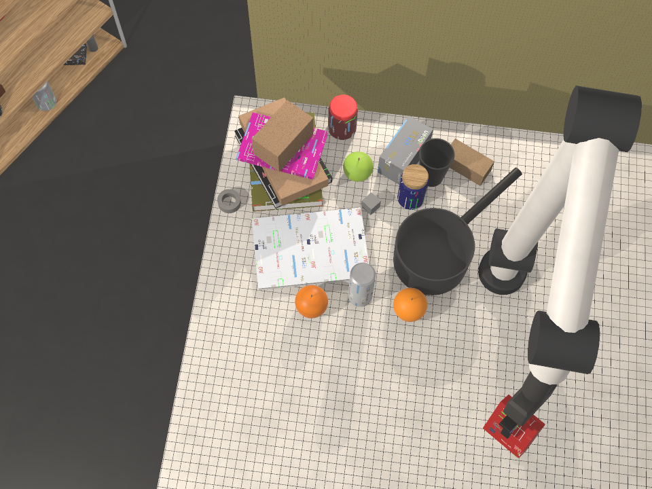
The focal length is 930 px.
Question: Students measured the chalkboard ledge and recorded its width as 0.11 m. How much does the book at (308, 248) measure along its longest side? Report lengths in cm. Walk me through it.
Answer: Distance ≈ 207.5 cm
Edge pixels: (254, 254), (365, 243)
Size in pixels = sqrt((365 - 254)^2 + (254 - 243)^2) = 112 px
Real size = distance * size in pixels / focal length = 207.5 * 112 / 930 = 25.0 cm
